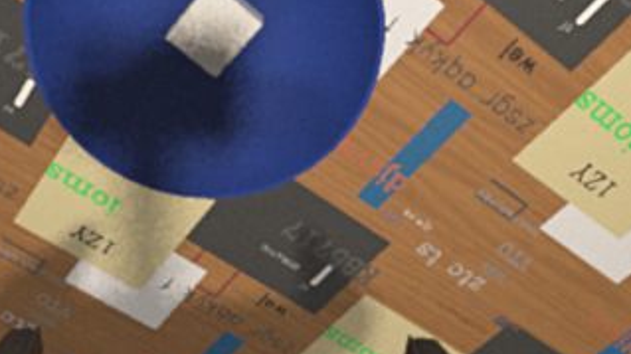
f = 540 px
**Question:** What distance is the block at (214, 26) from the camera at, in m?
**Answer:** About 0.292 m

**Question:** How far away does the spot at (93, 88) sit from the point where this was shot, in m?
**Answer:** About 0.309 m

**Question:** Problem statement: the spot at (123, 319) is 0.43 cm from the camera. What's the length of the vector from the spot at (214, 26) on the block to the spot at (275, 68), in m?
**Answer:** About 0.053 m

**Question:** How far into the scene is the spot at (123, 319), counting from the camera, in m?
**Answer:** That 0.43 cm doesn't fit this picture. I'd estimate 0.428 m.

